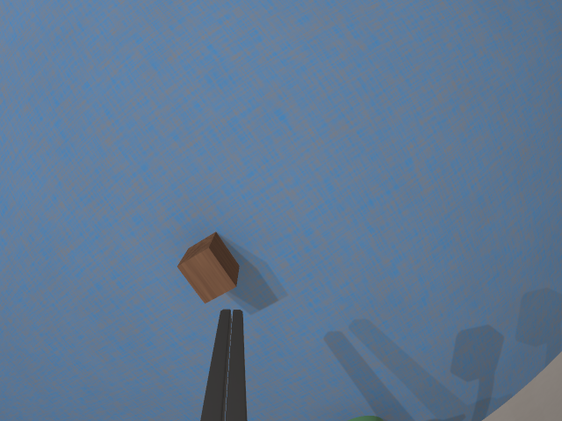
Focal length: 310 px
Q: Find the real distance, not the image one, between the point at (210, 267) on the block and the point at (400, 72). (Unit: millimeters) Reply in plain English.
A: Straight line: 158 millimetres.
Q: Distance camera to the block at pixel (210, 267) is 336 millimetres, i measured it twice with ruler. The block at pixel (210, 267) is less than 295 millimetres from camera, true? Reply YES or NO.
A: NO.
